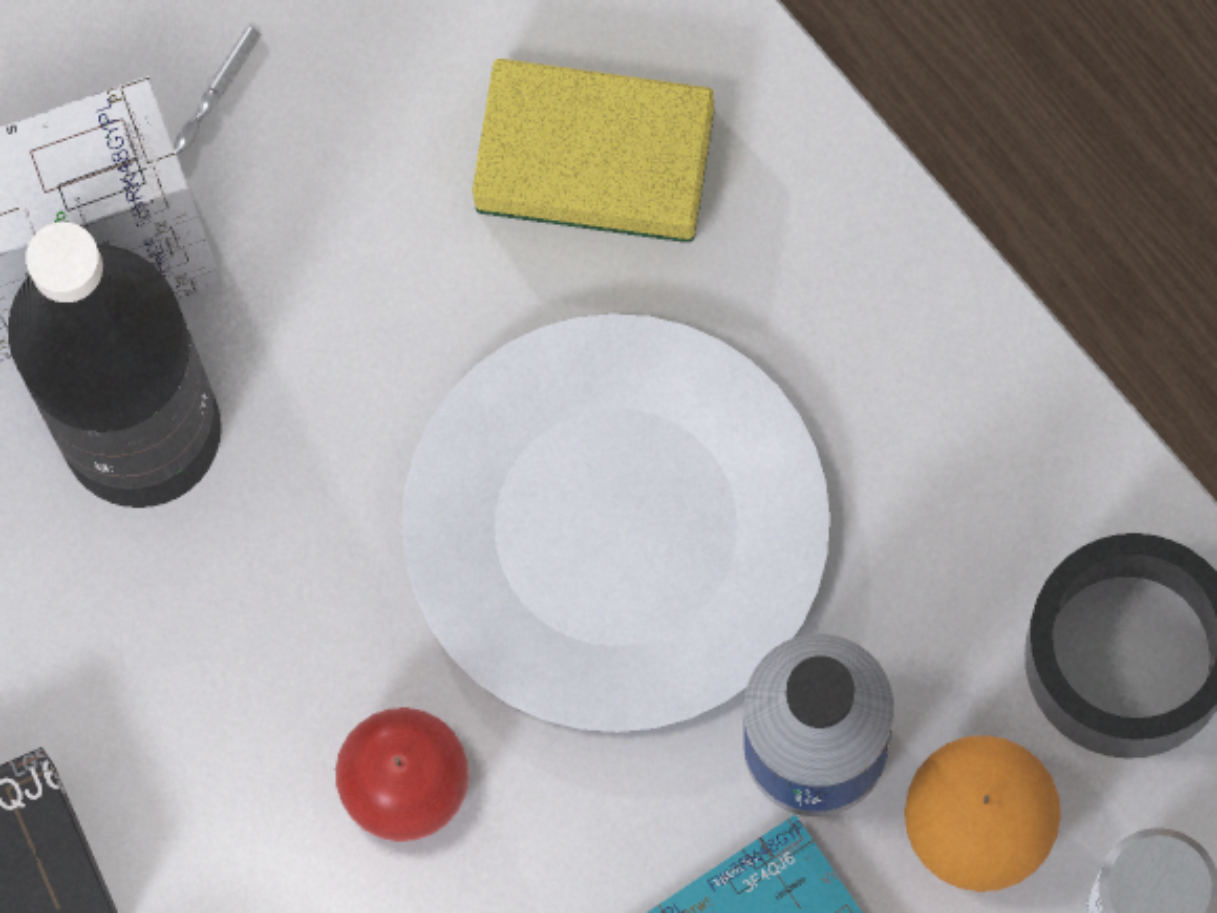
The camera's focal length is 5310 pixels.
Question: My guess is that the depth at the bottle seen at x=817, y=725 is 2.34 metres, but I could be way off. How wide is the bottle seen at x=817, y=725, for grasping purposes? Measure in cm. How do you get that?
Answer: Depth: about 236.4 cm
Edge pixels: (743, 725), (890, 725)
Apparent span = 890 - 743 = 147 px
Actual span = depth * apparent span / focal length = 236.4 * 147 / 5310 = 6.5 cm
